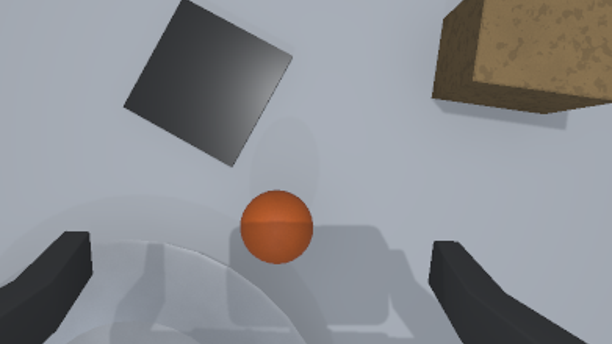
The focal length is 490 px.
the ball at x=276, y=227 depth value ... 0.251 meters
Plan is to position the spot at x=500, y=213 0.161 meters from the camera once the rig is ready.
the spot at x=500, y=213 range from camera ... 0.293 meters
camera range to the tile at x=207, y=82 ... 0.282 meters
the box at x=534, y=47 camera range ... 0.221 meters
